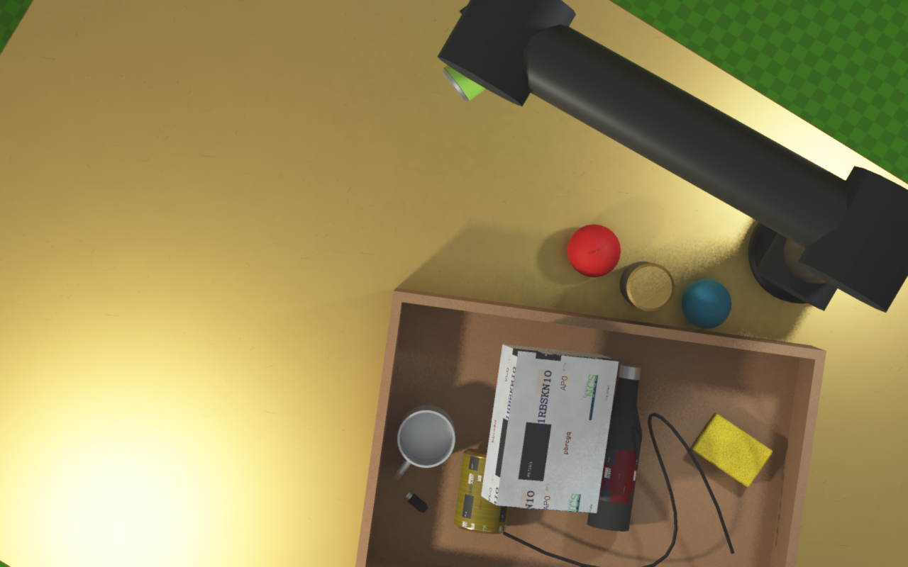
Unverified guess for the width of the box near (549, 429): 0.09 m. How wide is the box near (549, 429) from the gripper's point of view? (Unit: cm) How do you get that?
Distance ~ 267.6 cm
Opposite edges: (492, 422), (606, 438)
Size in pixels = sqrt((606 - 492)**2 + (438 - 422)**2) = 115 px
Focal length ~ 1970 px
Real size = distance * size in pixels / focal length = 267.6 * 115 / 1970 = 15.6 cm
